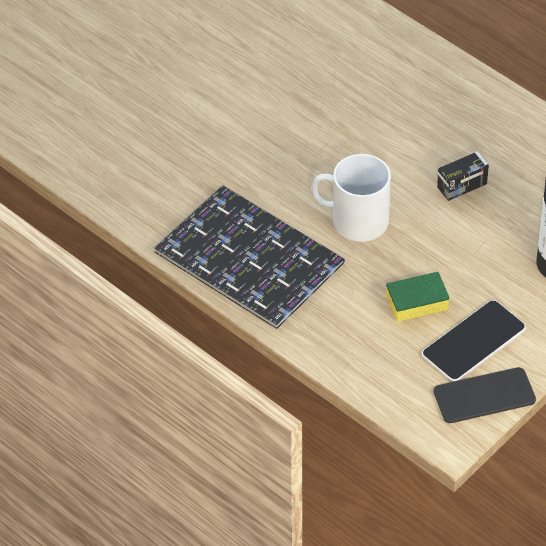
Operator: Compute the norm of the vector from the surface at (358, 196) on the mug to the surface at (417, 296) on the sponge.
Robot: ~18 cm
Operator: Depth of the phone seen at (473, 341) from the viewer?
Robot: ~372 cm
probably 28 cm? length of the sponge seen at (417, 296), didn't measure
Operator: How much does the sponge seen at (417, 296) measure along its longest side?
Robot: ~9 cm
